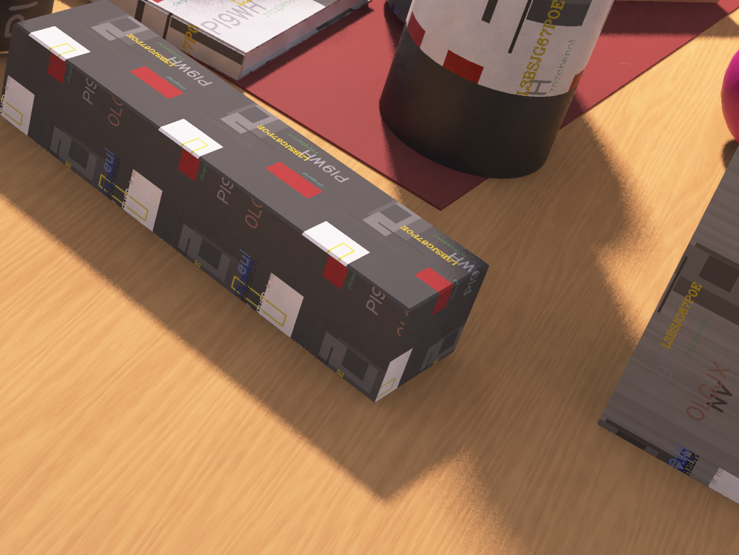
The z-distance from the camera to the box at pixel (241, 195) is 49 centimetres.
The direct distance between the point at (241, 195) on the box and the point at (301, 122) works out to 13 centimetres.
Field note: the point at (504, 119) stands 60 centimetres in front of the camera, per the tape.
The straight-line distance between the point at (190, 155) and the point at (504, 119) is 15 centimetres.
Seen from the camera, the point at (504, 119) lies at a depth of 60 centimetres.
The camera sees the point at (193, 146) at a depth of 50 centimetres.
